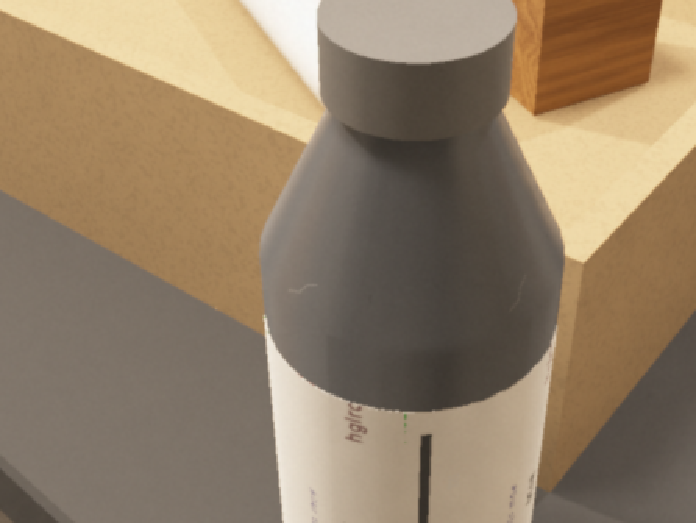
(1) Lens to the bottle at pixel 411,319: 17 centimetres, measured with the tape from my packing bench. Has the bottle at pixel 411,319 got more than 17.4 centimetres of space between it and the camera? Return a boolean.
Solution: False
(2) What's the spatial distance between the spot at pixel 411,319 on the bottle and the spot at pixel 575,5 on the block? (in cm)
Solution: 22.8
